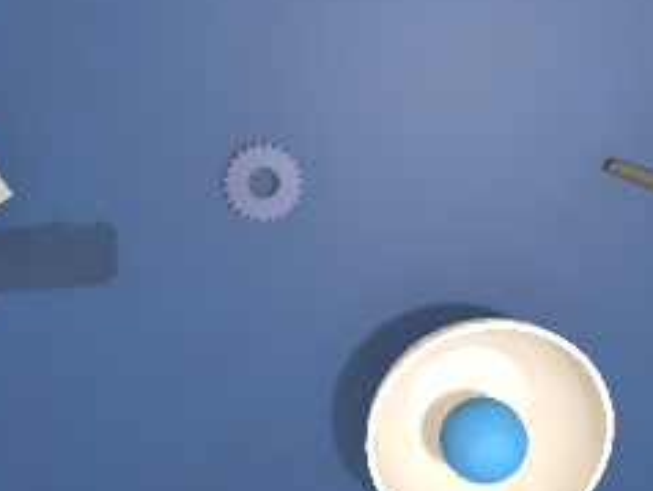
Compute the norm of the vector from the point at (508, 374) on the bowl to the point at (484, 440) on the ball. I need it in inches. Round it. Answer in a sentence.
I'd say 2 inches.
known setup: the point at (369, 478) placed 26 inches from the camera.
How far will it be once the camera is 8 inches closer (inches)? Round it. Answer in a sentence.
It works out to 18 inches.
